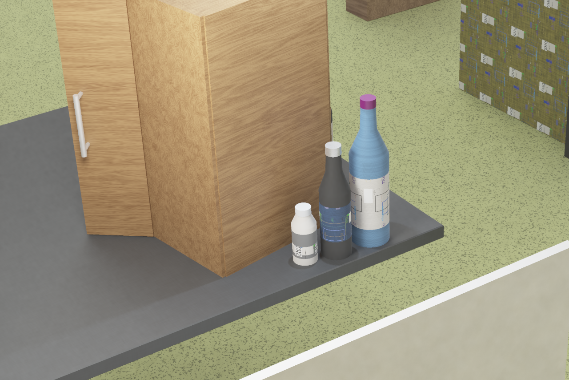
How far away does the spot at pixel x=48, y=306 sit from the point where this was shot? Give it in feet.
7.4 feet
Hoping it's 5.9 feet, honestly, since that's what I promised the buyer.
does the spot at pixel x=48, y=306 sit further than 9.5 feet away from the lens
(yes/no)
no
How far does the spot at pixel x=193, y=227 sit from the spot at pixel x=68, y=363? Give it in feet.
1.2 feet
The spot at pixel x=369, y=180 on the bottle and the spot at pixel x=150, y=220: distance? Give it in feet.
1.5 feet
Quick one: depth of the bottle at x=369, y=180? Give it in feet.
7.6 feet
